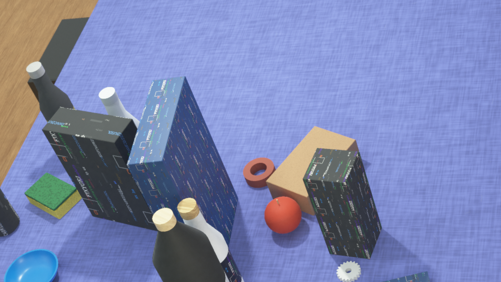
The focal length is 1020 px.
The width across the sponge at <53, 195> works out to 0.2 ft.
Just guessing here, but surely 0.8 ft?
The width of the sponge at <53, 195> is 0.2 ft.
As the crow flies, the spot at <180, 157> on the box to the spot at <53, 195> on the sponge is 1.5 ft.
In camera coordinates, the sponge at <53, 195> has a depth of 6.4 ft.
